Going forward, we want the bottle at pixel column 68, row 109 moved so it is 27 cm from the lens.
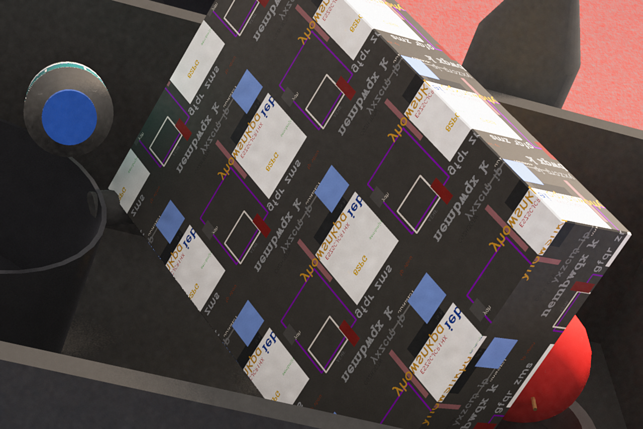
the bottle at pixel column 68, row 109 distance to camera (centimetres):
102.1
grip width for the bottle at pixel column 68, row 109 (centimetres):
5
